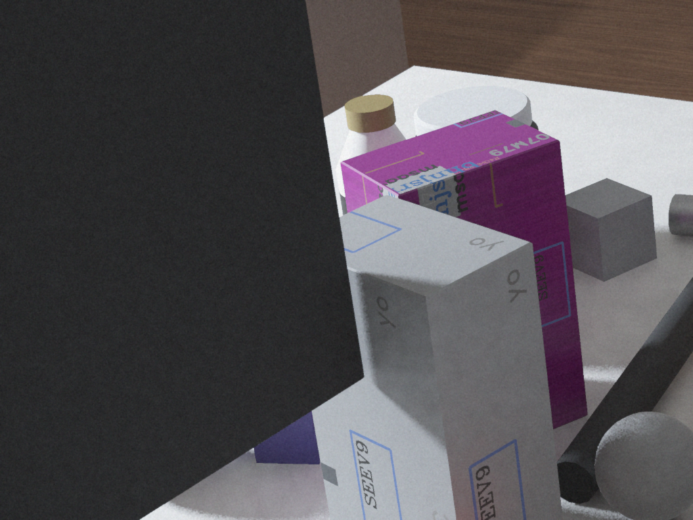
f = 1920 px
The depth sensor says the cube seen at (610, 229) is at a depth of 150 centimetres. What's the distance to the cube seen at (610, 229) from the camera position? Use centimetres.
150
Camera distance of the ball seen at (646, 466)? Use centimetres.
116.4
